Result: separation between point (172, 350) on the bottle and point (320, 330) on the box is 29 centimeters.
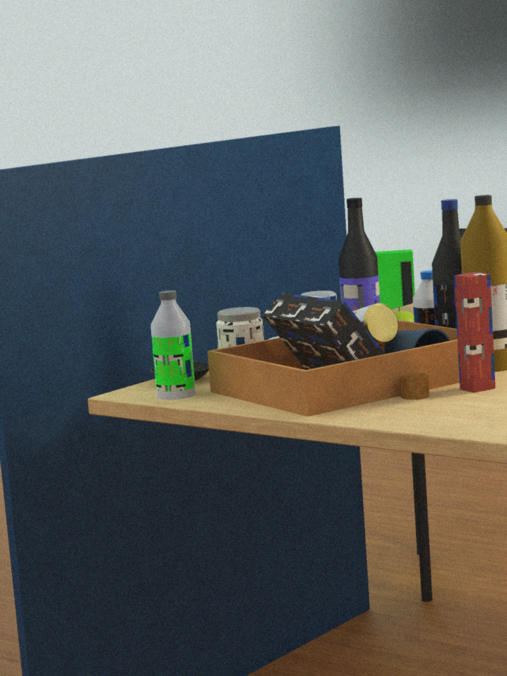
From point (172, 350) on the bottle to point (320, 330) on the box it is 29 centimeters.
